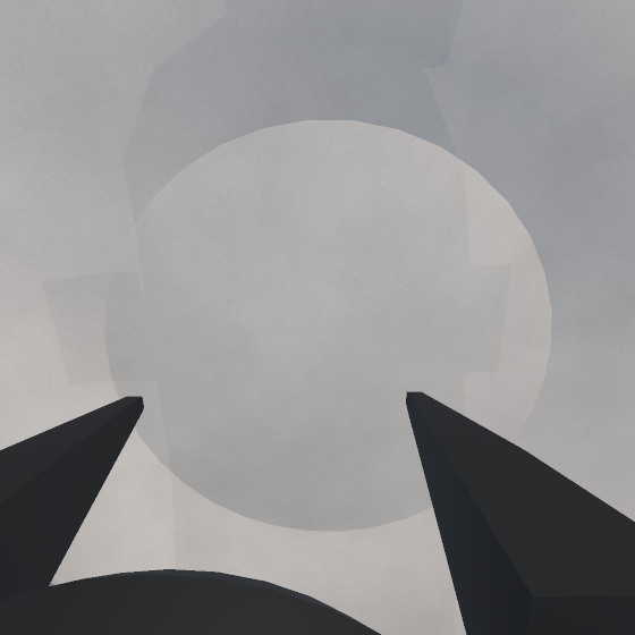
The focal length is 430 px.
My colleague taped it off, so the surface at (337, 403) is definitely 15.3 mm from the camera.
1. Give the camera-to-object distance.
It looks closer to 15.3 cm, so I'd double-check that 15.3 mm.
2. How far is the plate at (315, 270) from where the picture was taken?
Its depth is about 13.7 cm.
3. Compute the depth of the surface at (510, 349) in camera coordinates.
Around 14.5 cm.
